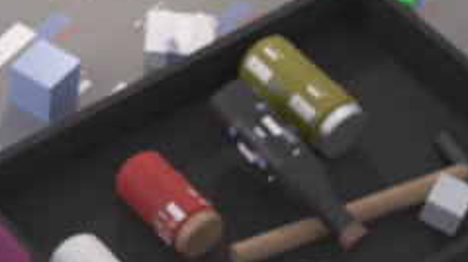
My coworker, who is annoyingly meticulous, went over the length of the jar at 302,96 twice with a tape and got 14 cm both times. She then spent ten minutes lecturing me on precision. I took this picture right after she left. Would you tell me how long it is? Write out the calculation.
True size ≈ 14.0 cm, as given
So the length is 14.0 cm.
